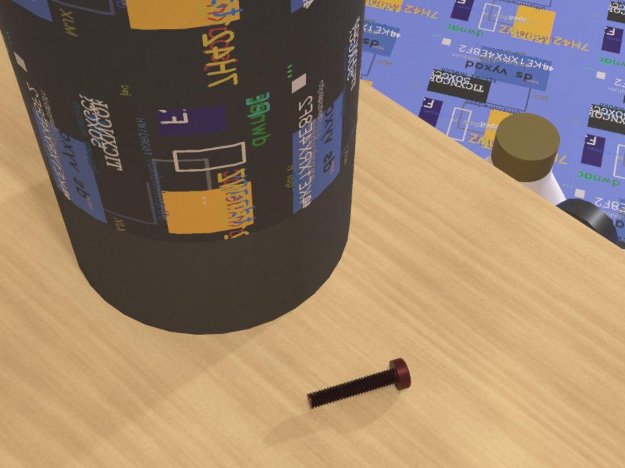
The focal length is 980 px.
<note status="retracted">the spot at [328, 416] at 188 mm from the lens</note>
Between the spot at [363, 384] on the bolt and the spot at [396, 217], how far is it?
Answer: 55 mm
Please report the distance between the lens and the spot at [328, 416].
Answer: 233 mm
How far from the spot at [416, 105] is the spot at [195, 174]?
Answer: 716 mm
